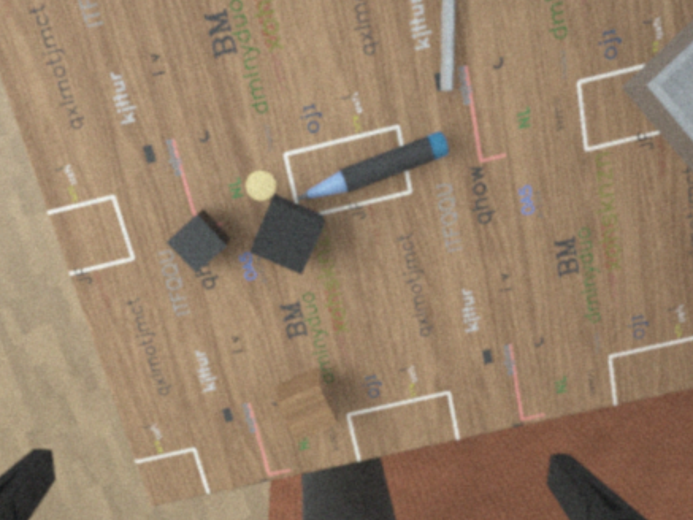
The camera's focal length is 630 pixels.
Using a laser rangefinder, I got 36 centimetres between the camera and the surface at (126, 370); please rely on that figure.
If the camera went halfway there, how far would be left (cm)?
18 centimetres
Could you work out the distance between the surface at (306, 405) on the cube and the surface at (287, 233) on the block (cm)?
About 9.7 centimetres
